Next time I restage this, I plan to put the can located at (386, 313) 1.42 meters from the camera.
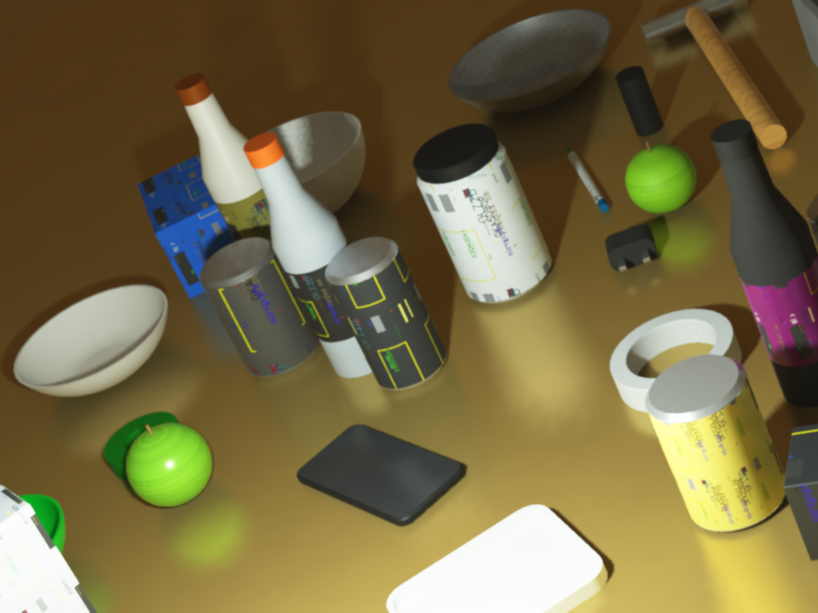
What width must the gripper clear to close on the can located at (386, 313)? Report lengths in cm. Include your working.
Depth ≈ 178.1 cm
Endpoints: (352, 330), (420, 297)
Size in the image = √((420 − 352)² + (330 − 297)²) = 76 px
Focal length ≈ 2100 px
True size = depth × size in the image ÷ focal length = 178.1 × 76 ÷ 2100 = 6.4 cm
